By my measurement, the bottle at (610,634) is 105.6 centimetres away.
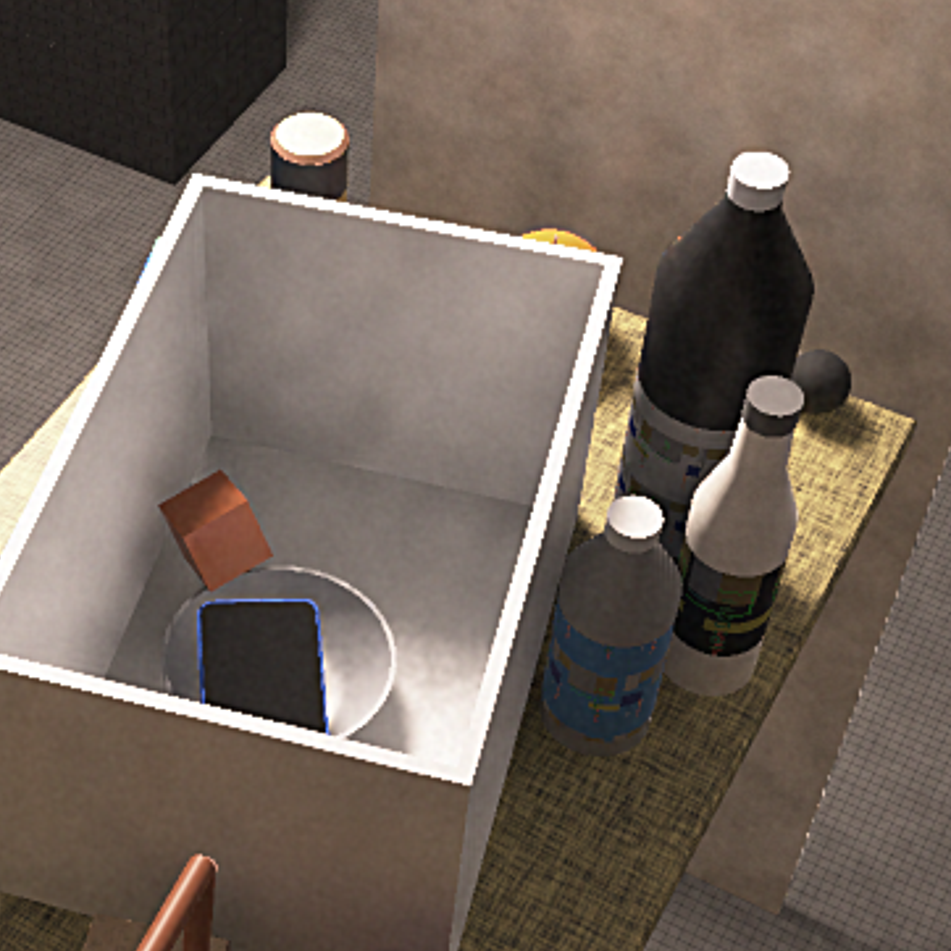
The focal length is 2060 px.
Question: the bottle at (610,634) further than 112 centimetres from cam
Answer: No

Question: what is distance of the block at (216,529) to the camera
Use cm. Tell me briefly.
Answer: The camera is 114.6 centimetres from the block at (216,529).

